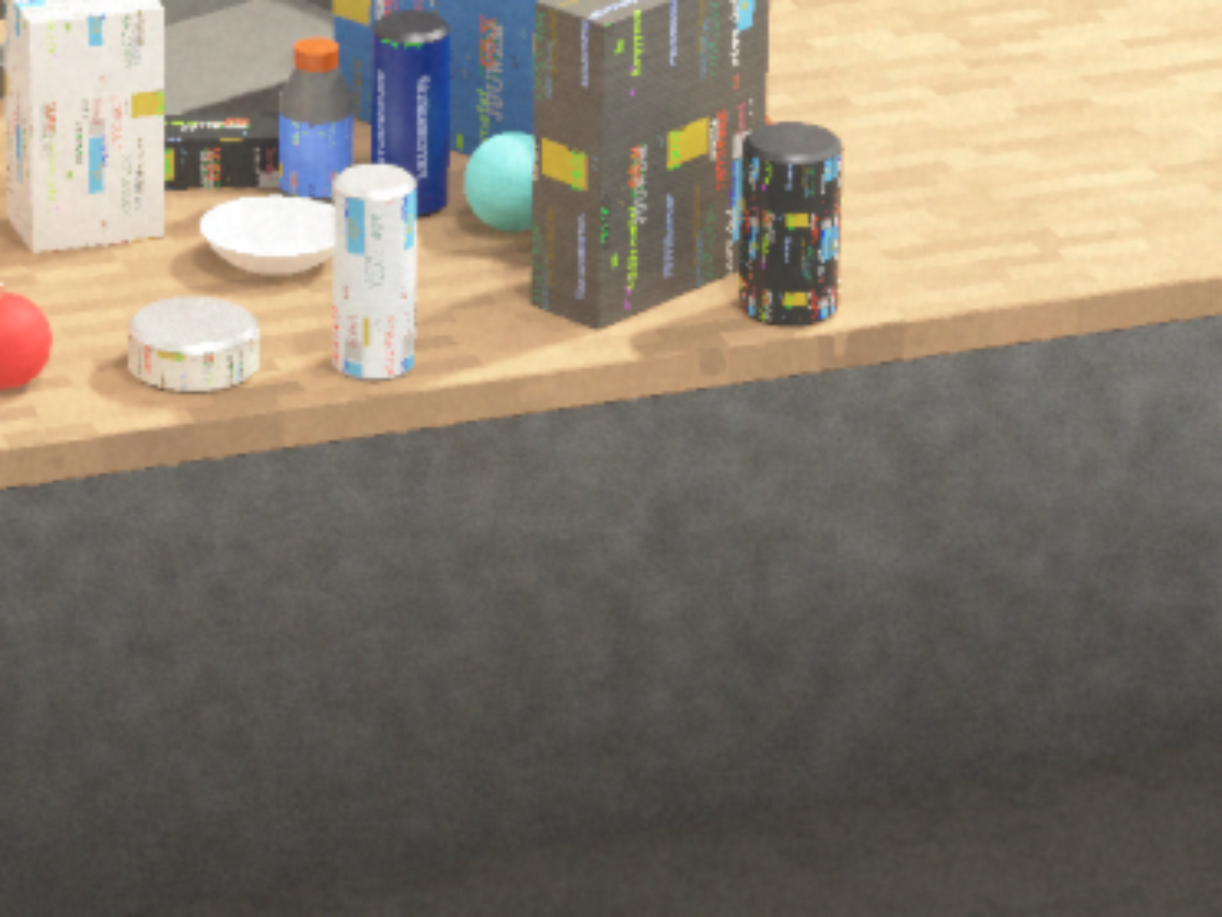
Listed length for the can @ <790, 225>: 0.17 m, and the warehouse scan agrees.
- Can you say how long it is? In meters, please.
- 0.17 m.
